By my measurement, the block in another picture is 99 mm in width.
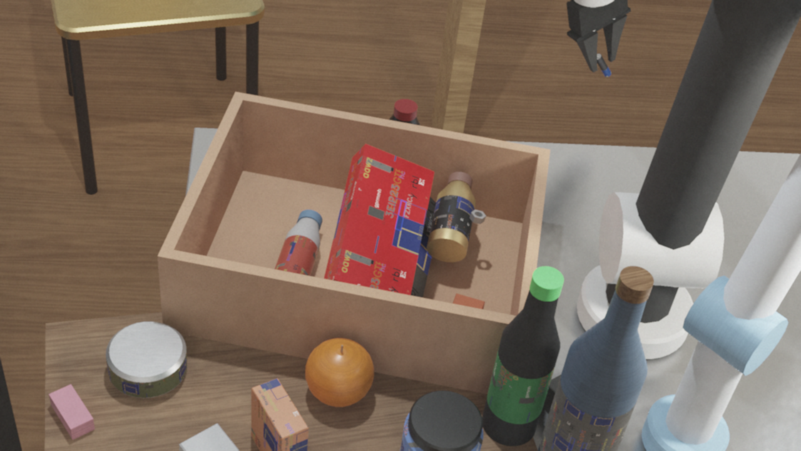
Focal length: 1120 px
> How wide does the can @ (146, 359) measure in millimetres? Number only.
83
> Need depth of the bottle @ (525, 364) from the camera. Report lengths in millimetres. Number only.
1110
